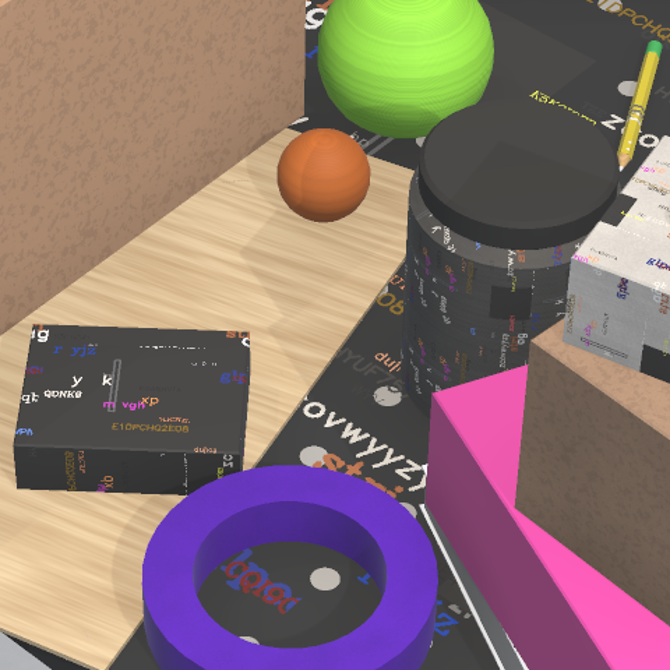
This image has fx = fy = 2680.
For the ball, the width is 4.2 cm.
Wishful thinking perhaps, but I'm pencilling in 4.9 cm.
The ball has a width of 4.2 cm.
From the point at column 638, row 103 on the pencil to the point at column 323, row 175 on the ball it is 18 cm.
